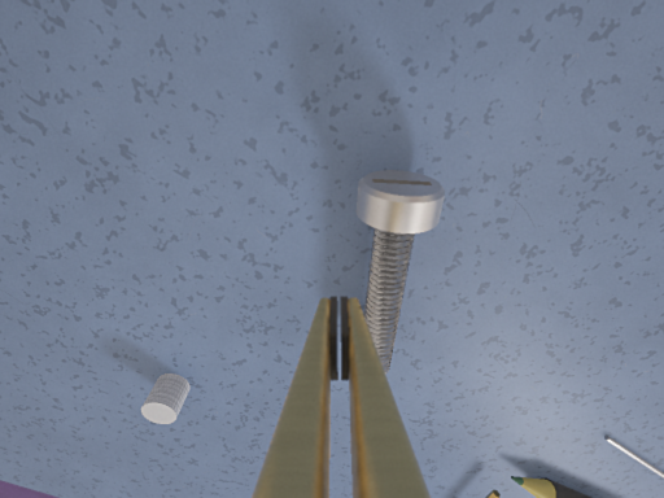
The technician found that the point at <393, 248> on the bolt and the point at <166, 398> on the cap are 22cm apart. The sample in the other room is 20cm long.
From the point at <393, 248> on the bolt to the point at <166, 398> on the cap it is 22cm.
